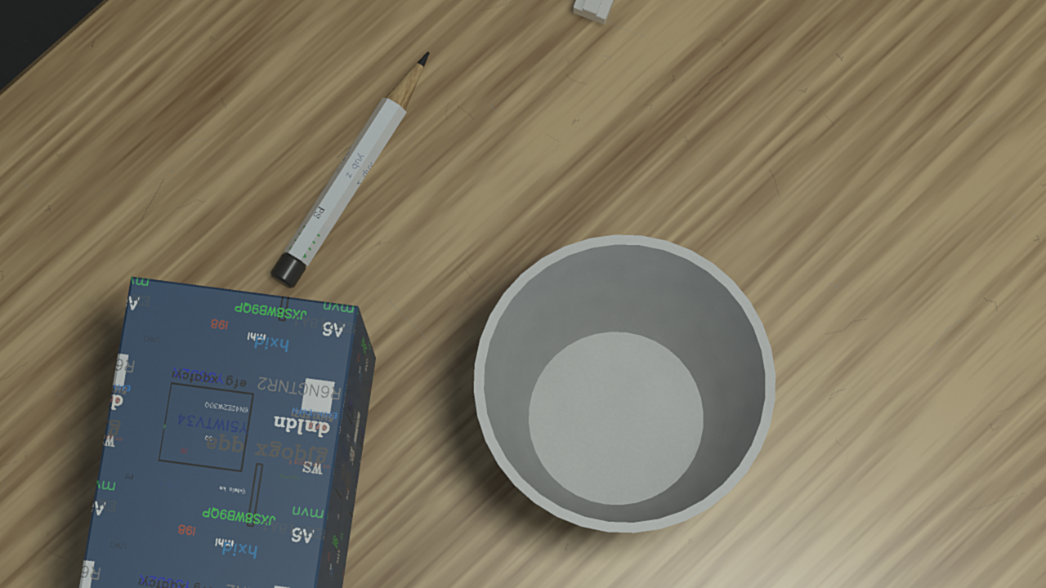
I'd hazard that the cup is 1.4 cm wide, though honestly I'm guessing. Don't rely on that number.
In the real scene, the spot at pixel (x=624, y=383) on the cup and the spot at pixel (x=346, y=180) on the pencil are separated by 11.5 cm, point to point.
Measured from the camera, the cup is 84.4 cm away.
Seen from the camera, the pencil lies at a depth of 85.2 cm.
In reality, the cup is 9 cm wide.
